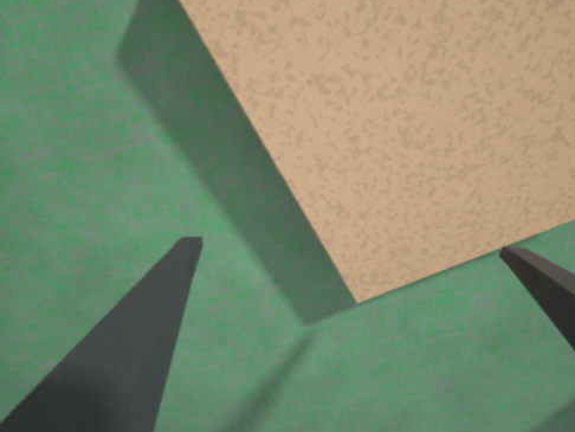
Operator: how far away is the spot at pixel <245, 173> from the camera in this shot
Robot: 15.7 centimeters
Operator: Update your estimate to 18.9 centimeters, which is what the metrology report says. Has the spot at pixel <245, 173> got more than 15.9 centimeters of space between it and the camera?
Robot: yes
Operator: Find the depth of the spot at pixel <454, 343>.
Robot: 27.6 centimeters
